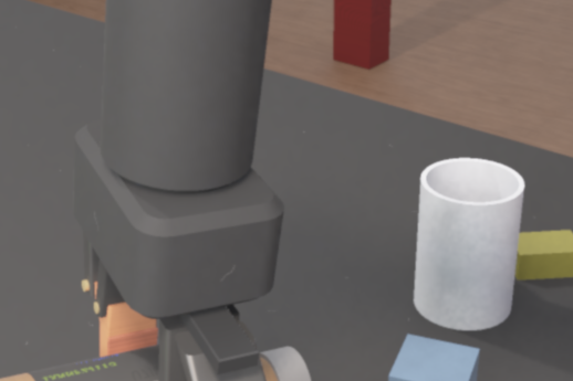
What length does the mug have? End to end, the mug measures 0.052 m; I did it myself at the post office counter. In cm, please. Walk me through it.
Physical size = 5.2 cm, as given
Answer: 5.2 cm
